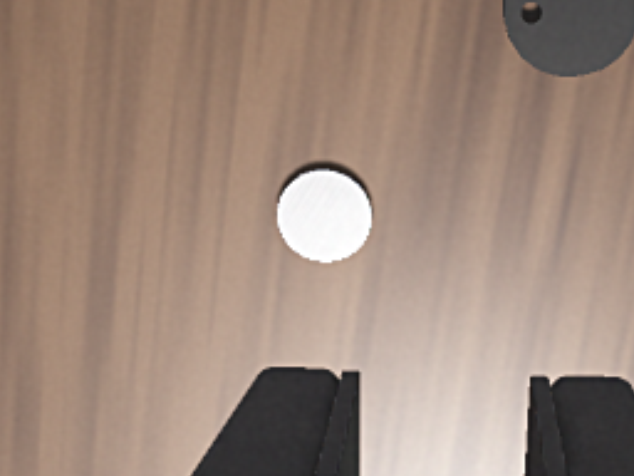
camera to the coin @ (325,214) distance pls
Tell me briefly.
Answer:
About 21.6 centimeters.
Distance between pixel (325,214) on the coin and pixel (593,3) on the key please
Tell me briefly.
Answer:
Just about 6.7 centimeters.
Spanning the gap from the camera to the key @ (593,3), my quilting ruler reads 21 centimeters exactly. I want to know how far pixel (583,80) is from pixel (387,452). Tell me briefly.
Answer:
Straight line: 9.5 centimeters.
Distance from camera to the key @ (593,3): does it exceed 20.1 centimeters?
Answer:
yes
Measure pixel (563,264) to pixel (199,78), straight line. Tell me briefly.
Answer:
Straight line: 8.7 centimeters.
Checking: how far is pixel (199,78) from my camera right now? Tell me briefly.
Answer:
It's 22.6 centimeters away.
